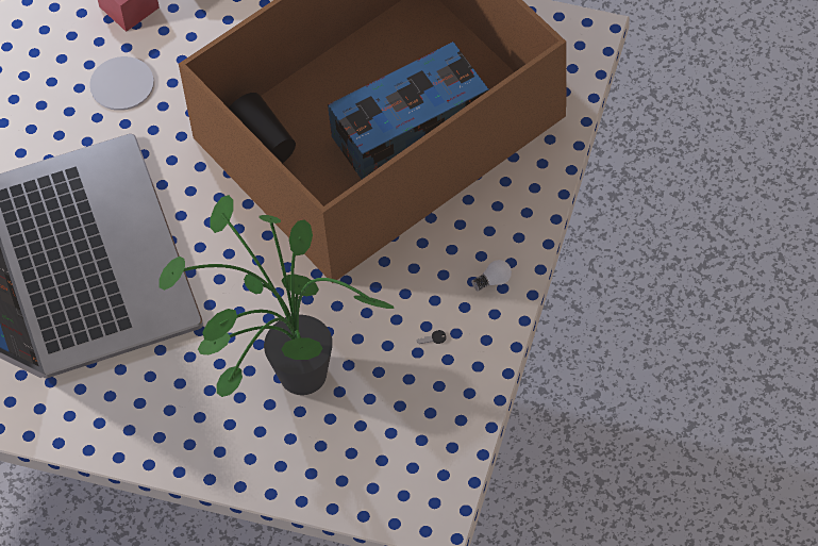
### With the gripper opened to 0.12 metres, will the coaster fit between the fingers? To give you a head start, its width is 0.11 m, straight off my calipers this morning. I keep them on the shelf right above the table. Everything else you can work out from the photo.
yes

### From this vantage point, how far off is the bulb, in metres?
The camera is 4.61 metres from the bulb.

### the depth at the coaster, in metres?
That's 4.86 metres.

